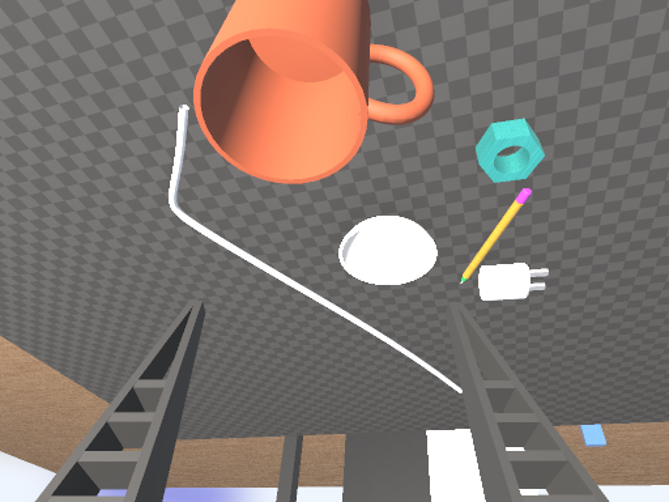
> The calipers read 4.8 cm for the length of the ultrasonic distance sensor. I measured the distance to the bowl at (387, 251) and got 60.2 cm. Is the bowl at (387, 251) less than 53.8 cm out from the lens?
no
